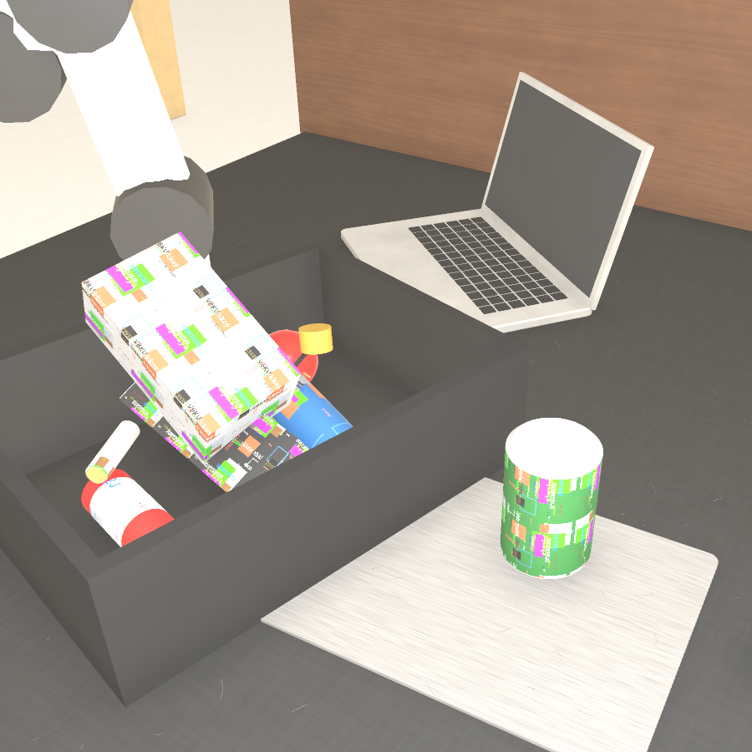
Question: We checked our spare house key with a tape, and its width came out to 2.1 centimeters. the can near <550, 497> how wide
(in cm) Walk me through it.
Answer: Depth ≈ 68.0 cm
Edge pixels: (503, 495), (597, 500)
Size in the image = √((597 − 503)² + (500 − 495)²) = 94 px
Focal length ≈ 900 px
True size = depth × size in the image ÷ focal length = 68.0 × 94 ÷ 900 = 7.1 cm
